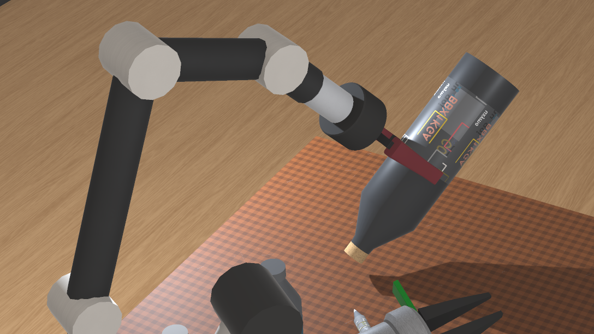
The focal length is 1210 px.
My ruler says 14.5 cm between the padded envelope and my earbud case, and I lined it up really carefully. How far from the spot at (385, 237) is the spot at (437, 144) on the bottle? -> Around 14.3 cm.
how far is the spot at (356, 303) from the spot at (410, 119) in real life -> Around 172.8 cm.
